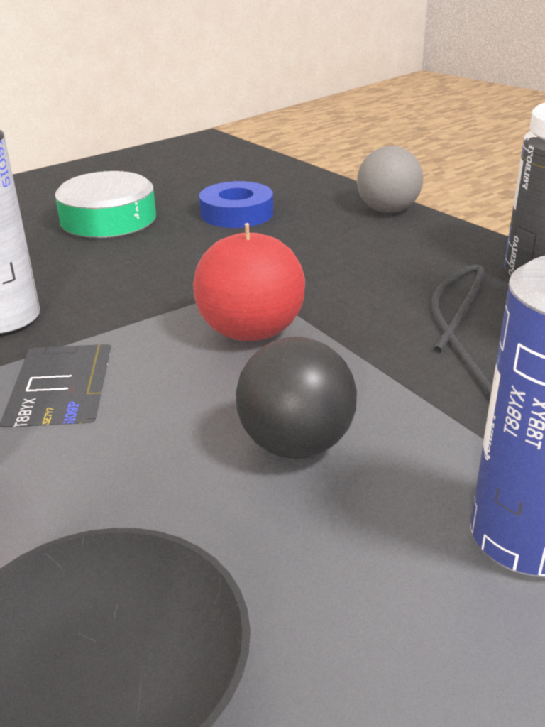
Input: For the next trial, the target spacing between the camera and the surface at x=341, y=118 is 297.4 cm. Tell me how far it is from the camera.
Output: Somewhere near 331.5 cm.
